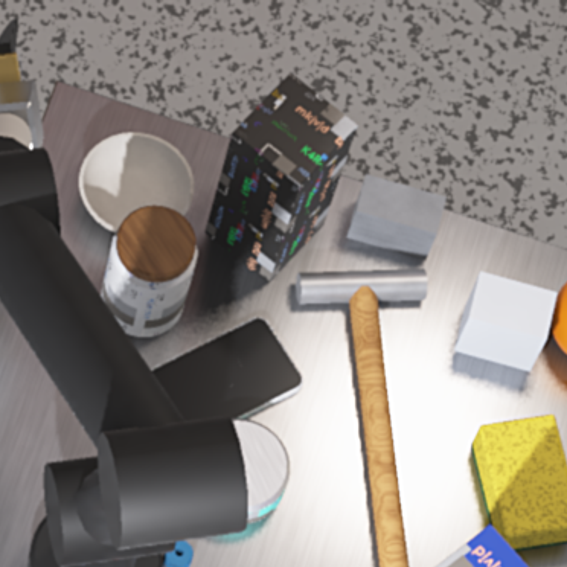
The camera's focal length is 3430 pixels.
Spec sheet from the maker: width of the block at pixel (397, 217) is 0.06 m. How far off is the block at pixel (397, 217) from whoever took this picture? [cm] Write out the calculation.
Physical span ≈ 6.0 cm (from the question)
Opposite edges: (355, 205), (438, 229)
Span in the image = √((438 - 355)² + (229 - 205)²) = 86 px
Depth = focal length · physical span / span in the image = 3430 · 6.0 / 86 = 239.3 cm
